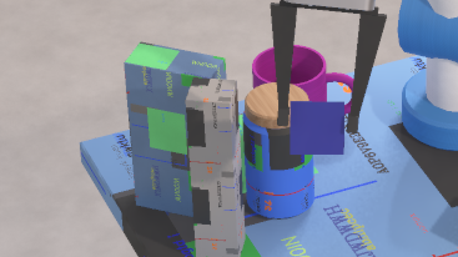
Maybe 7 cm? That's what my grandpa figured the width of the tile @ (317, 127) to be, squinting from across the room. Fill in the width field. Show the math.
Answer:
Distance from the camera ≈ 237.2 cm
Edge pixels: (291, 127), (343, 127)
Size in the image = 343 − 291 = 52 px
Focal length ≈ 2550 px
True size = distance from the camera × size in the image / focal length = 237.2 × 52 / 2550 = 4.8 cm
